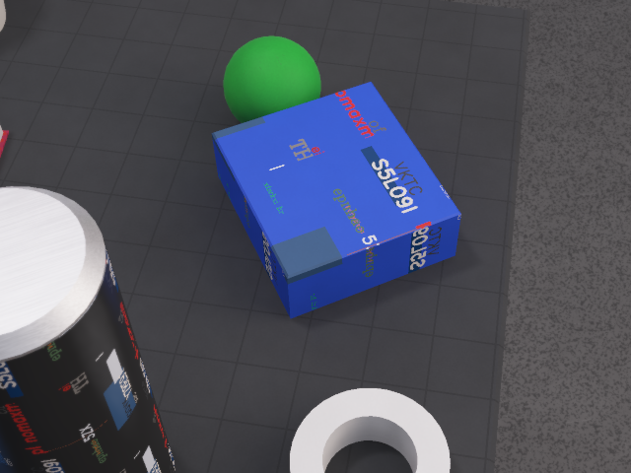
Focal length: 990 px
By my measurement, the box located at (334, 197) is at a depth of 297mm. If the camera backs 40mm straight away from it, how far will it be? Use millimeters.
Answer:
337mm.
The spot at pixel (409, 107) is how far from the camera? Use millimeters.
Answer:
Around 350mm.
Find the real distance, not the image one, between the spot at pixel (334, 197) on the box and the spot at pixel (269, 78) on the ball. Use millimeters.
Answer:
Around 49mm.
